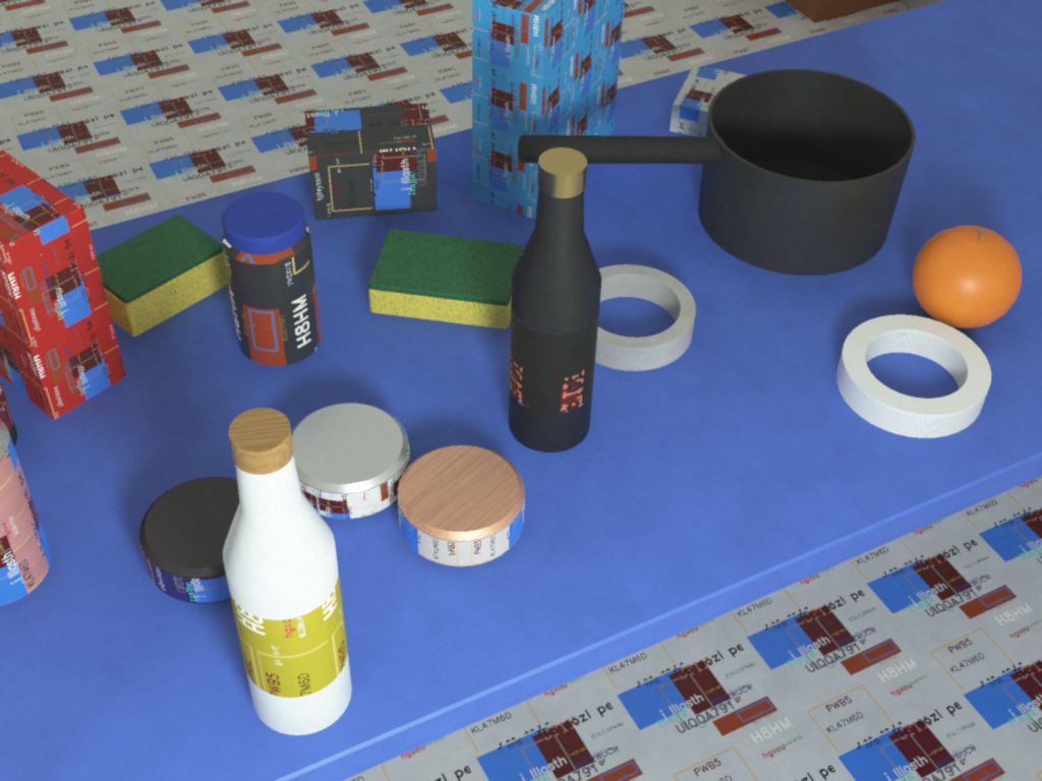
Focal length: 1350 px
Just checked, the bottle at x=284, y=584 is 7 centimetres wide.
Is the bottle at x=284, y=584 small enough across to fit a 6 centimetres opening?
No.
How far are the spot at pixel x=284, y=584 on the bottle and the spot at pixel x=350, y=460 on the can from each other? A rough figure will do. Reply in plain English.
Straight line: 26 centimetres.
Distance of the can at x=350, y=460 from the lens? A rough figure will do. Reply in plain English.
112 centimetres.
